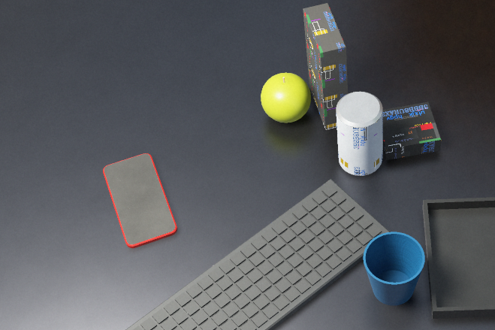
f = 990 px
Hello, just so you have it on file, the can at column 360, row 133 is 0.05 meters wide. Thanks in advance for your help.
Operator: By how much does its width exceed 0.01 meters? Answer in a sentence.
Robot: That comes to 0.04 meters.
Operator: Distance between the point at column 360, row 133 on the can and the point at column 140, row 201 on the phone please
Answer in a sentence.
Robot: I get 0.27 meters.
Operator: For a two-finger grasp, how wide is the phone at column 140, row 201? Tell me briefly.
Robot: 0.06 meters
